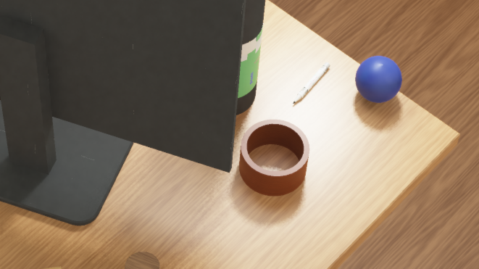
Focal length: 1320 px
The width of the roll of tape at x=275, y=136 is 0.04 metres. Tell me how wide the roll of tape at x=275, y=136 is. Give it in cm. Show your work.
True size ~ 4.0 cm (given)
No estimate is needed, so the answer is 4.0 cm.
